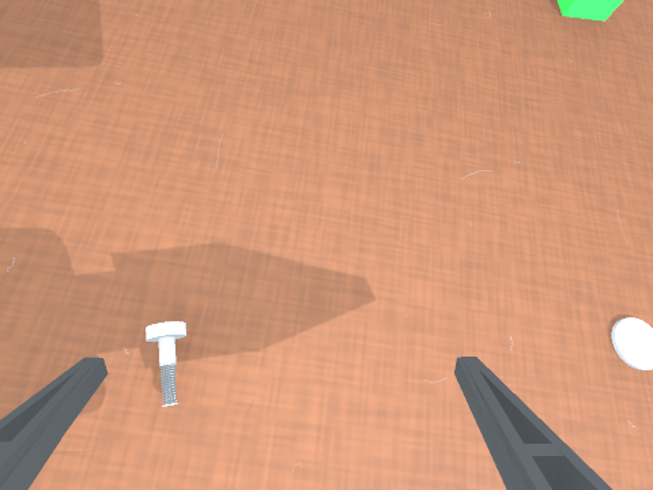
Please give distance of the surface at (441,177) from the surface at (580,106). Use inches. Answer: 3.7 in
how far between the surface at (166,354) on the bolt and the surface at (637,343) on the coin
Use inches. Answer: 6.9 in
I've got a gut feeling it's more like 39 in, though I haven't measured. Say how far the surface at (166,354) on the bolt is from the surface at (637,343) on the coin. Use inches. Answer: 6.9 in
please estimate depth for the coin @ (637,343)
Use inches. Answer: 5.9 in
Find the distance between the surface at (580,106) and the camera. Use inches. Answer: 7.7 in
